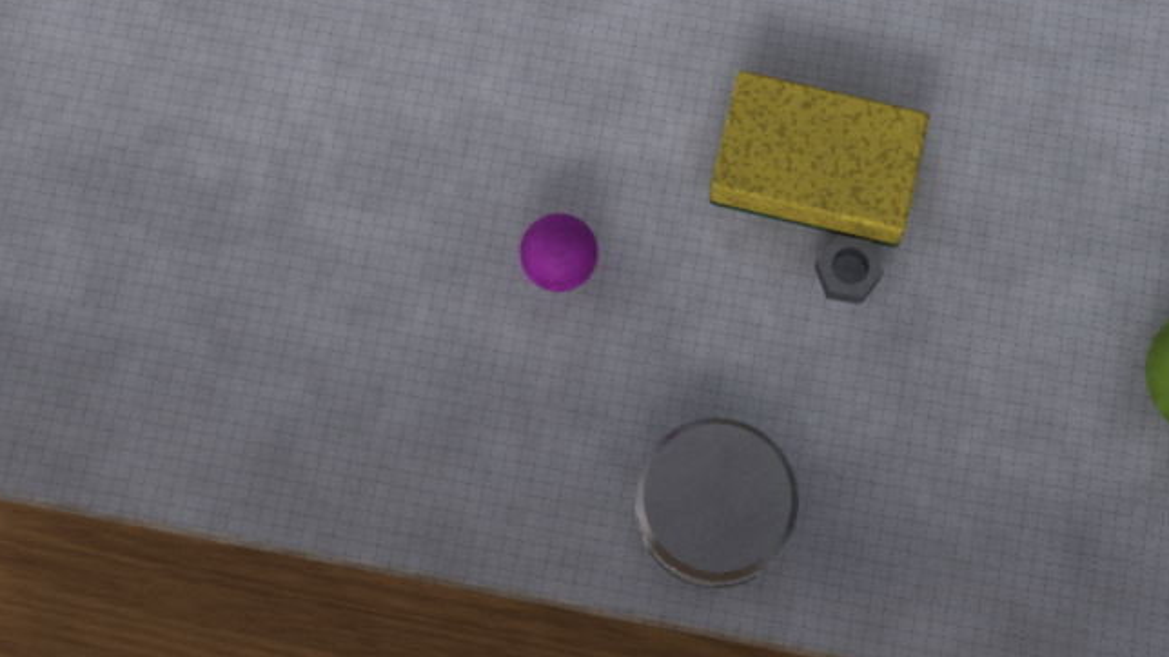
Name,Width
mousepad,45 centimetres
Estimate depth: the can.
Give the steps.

True span ≈ 8.4 cm
Edge pixels: (636, 502), (797, 502)
Span in the image = 797 - 636 = 161 px
Focal length ≈ 2490 px
Distance from the camera = focal length · true span / span in the image = 2490 · 8.4 / 161 = 129.9 cm
